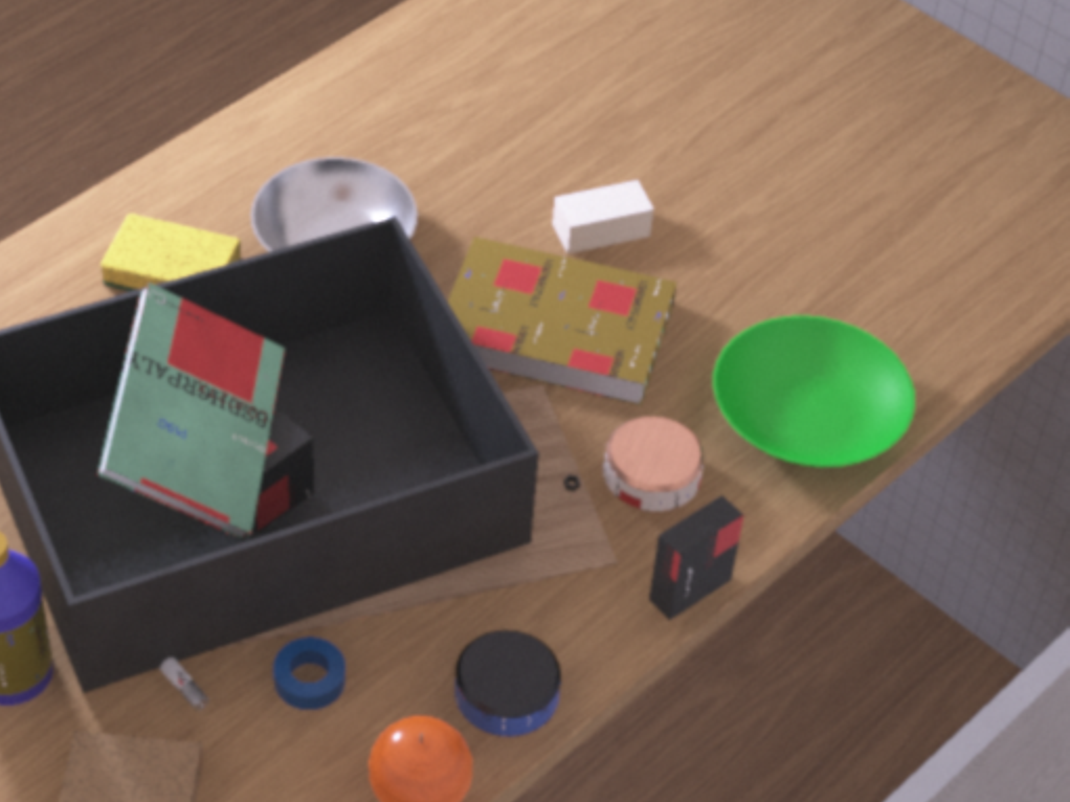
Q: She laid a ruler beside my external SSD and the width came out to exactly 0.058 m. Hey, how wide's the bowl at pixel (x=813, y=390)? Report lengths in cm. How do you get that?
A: Depth ≈ 209.1 cm
Endpoints: (715, 391), (914, 391)
Apparent span = 914 − 715 = 199 px
Focal length ≈ 2350 px
Actual span = depth × apparent span ÷ focal length = 209.1 × 199 ÷ 2350 = 17.7 cm
